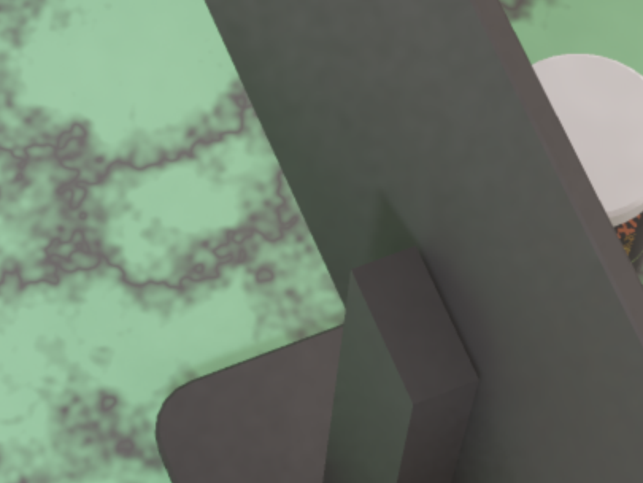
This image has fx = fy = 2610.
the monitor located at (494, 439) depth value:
92cm
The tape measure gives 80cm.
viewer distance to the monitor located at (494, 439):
80cm
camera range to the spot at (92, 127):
109cm
